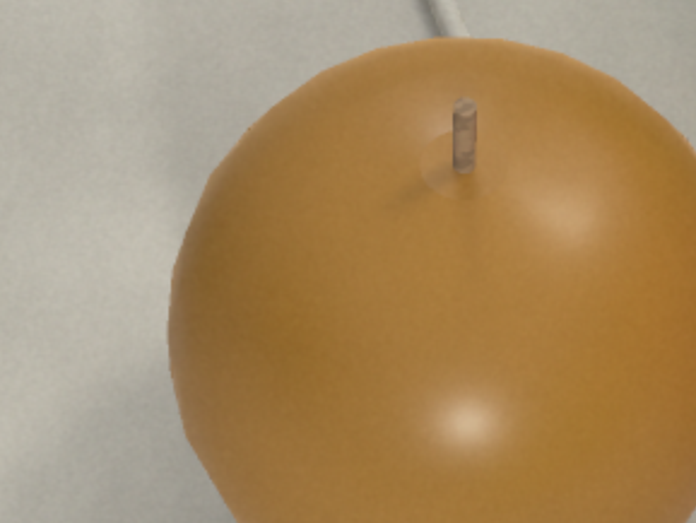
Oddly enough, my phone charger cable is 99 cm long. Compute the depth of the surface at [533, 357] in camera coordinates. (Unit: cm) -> approx. 43.6 cm
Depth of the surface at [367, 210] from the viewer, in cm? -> approx. 44.2 cm
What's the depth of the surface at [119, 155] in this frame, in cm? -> approx. 52.4 cm
